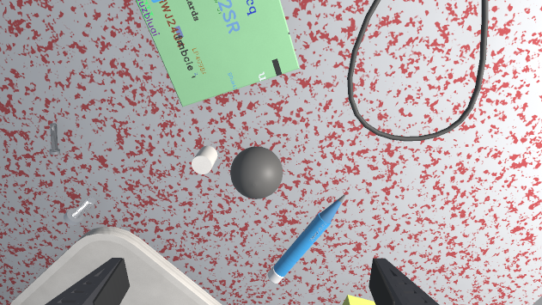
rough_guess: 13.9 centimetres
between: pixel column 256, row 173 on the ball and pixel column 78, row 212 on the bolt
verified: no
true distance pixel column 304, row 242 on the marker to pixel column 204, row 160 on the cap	12 centimetres.
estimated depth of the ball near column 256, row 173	22.8 centimetres.
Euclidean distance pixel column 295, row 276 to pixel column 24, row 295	28.7 centimetres.
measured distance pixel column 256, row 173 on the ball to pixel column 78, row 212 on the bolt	18 centimetres.
